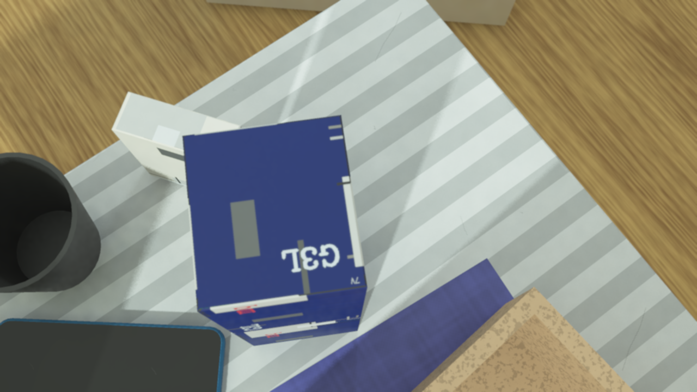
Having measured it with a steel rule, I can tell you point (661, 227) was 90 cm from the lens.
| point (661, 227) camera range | 90 cm |
